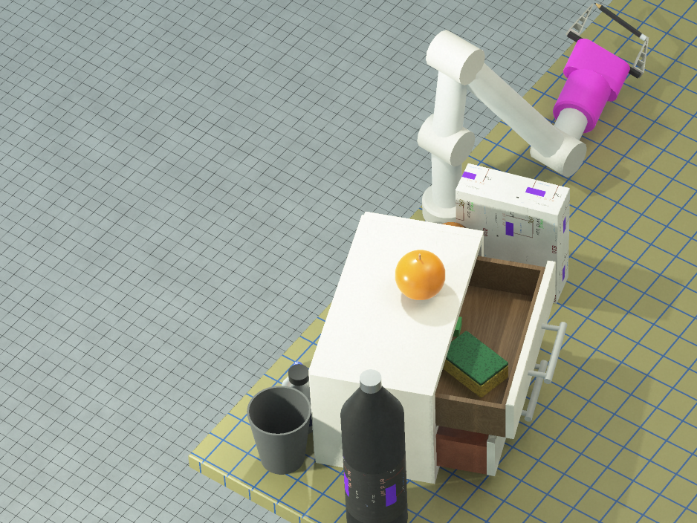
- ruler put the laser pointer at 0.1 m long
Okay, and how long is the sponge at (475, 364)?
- 0.09 m
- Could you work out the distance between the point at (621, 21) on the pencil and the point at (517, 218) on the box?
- 0.53 m
